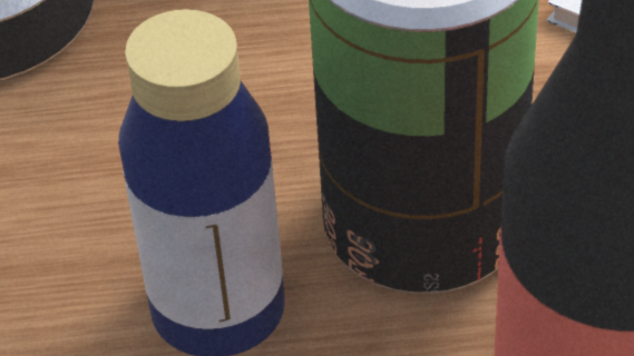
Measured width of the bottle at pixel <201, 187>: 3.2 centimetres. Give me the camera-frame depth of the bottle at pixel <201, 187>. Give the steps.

Actual size = 3.2 cm (given)
Edge pixels: (128, 195), (272, 171)
Size in the image = sqrt((272 - 128)**2 + (195 - 171)**2) = 146 px
Focal length ~ 1810 px
Depth = focal length * actual size / size in the image = 1810 * 3.2 / 146 = 39.7 cm
